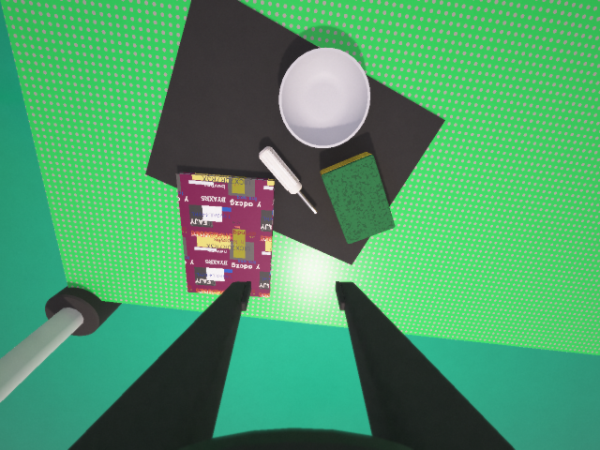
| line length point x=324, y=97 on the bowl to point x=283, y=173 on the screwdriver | 10.9 centimeters. |
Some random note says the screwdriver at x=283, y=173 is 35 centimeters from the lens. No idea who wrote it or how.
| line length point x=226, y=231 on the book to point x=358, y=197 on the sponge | 20 centimeters. |
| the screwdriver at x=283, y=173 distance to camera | 36 centimeters. |
